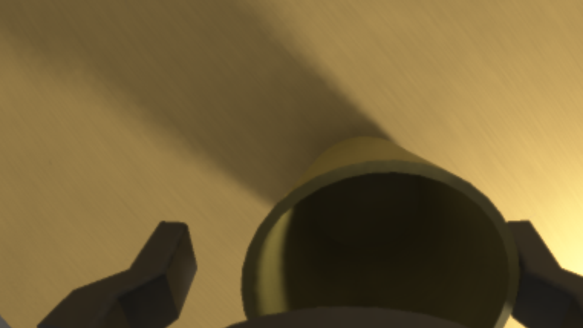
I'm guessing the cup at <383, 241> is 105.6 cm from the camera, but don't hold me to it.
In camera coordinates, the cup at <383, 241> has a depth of 19.9 cm.
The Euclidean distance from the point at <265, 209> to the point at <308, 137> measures 3.8 cm.
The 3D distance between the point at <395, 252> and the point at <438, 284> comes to 3.7 cm.
